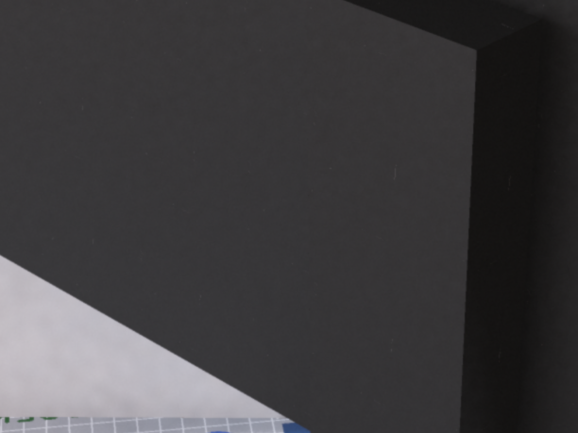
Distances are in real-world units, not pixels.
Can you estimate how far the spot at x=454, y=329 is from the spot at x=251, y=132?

~0.105 metres

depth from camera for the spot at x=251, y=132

~0.537 metres

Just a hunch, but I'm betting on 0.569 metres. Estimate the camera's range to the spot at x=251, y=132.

~0.537 metres

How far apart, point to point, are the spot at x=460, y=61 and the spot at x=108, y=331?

~0.351 metres

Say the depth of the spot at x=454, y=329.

~0.465 metres

